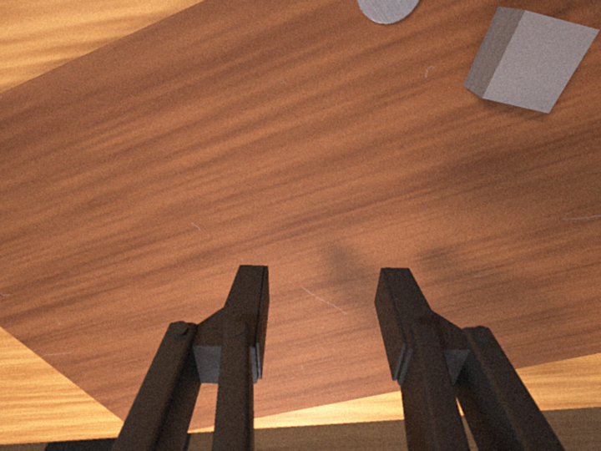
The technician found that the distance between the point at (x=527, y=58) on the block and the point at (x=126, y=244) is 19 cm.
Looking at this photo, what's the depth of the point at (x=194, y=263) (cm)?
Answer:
roughly 19.2 cm
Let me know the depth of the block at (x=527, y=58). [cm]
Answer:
roughly 11.7 cm
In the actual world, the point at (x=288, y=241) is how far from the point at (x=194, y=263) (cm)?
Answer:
roughly 5.3 cm
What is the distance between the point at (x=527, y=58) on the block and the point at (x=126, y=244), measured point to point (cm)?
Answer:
19 cm
